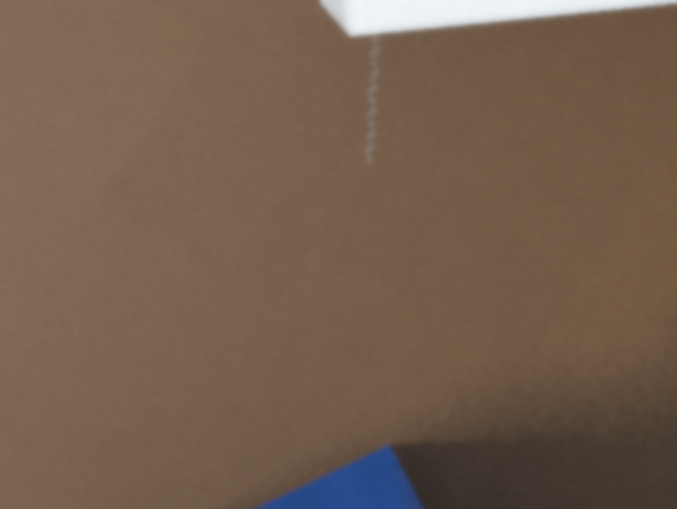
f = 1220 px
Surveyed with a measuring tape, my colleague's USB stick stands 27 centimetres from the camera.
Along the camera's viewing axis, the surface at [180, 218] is 11.3 centimetres out.
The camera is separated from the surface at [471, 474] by 12 centimetres.
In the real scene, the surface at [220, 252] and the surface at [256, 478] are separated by 2.3 centimetres, point to point.
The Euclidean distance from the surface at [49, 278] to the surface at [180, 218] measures 1.3 centimetres.
